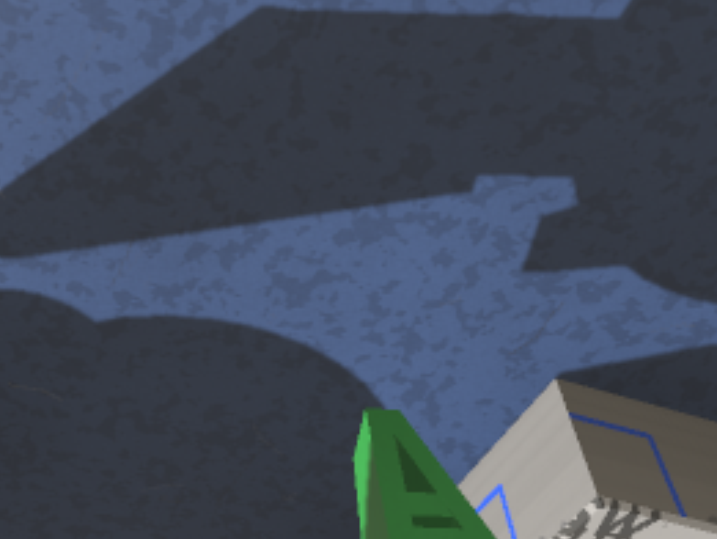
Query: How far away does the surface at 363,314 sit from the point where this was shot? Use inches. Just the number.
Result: 5.5
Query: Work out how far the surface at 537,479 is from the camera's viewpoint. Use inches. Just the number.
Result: 5.9
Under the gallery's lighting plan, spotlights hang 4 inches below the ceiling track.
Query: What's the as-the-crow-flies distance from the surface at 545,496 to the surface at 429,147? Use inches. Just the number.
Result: 2.1
